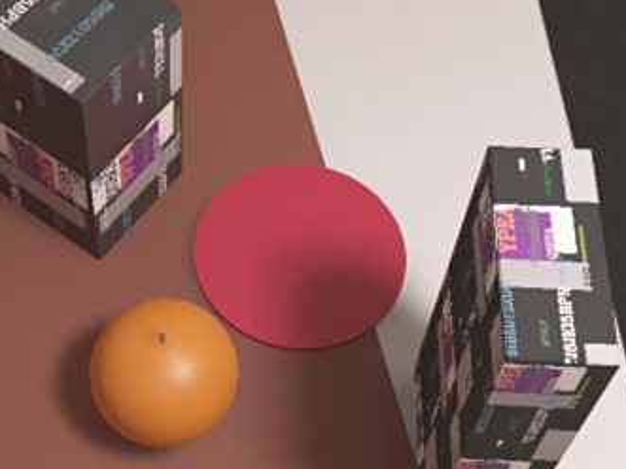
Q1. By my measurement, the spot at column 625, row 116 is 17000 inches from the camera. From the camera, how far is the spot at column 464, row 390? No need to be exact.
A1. 19 inches.

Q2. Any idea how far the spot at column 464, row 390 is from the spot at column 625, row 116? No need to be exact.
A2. 52 inches.

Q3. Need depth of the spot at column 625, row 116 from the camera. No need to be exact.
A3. 17000 inches can't be right. It looks like about 69 inches.

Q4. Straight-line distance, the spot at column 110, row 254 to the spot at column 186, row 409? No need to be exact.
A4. 5 inches.

